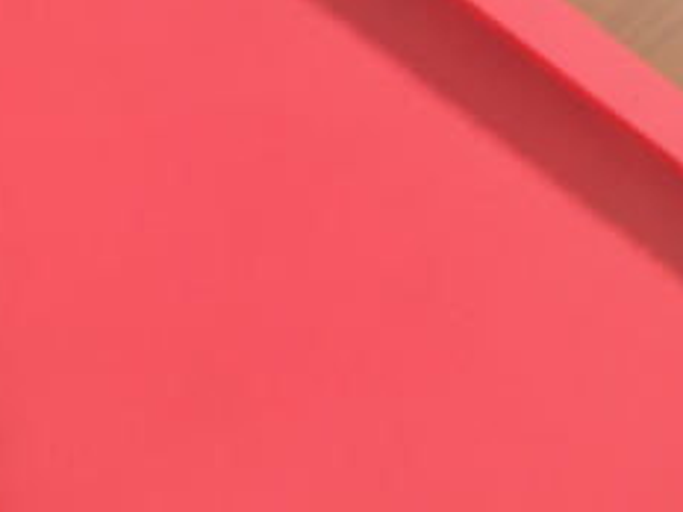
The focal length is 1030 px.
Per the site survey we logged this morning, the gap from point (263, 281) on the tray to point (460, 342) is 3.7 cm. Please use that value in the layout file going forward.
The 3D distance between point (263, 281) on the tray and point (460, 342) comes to 3.7 cm.
